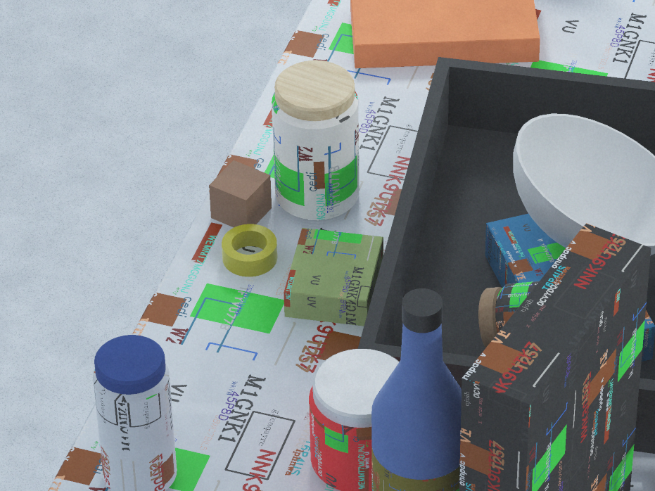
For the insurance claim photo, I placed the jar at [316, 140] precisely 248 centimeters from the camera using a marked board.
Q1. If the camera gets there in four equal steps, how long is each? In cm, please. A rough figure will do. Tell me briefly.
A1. It works out to 62 centimeters.

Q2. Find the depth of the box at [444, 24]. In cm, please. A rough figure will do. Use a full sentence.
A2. The box at [444, 24] has a depth from the camera of 272 centimeters.

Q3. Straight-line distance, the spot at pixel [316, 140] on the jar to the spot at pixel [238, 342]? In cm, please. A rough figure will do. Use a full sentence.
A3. In the real scene, the spot at pixel [316, 140] on the jar and the spot at pixel [238, 342] are separated by 20 centimeters, point to point.

